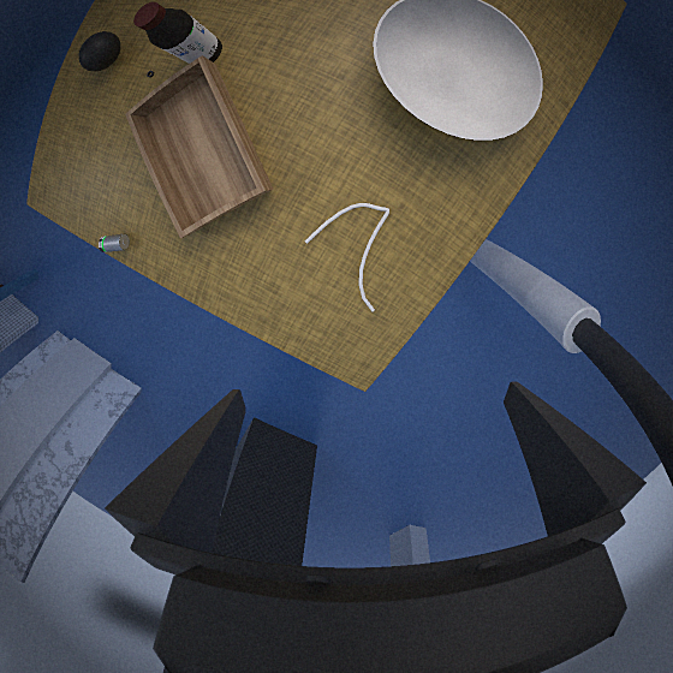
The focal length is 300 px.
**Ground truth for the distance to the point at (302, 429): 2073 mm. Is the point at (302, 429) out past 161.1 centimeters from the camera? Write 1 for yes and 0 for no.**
1

